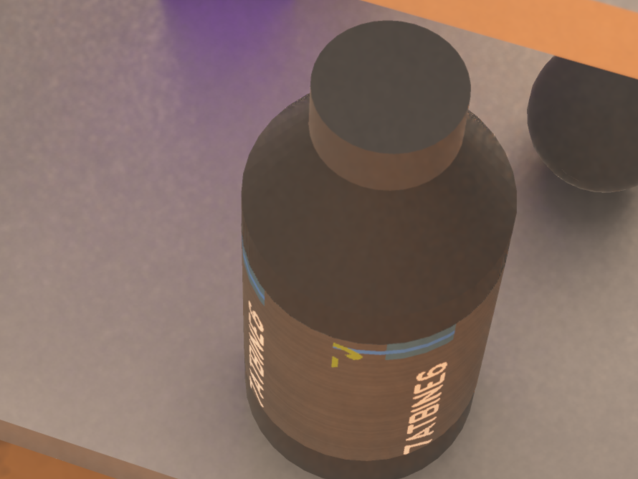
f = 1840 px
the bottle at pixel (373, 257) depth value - 14.1 inches
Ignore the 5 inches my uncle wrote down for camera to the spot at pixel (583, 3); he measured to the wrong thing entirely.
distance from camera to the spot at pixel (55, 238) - 18.6 inches
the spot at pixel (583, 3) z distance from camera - 9.5 inches
